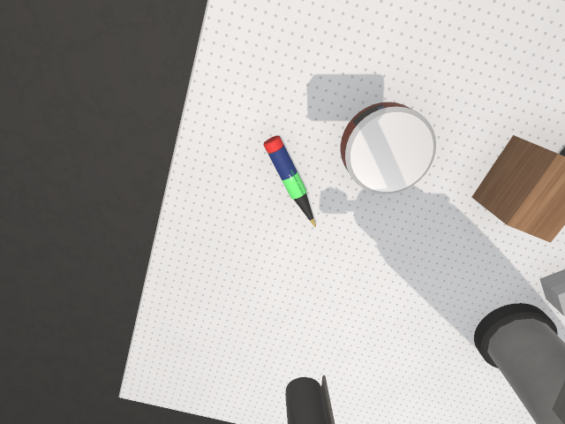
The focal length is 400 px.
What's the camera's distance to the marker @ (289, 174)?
The distance between the lens and the marker @ (289, 174) is 16 inches.

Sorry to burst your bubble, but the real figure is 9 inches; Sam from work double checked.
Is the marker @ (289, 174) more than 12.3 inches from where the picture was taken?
no

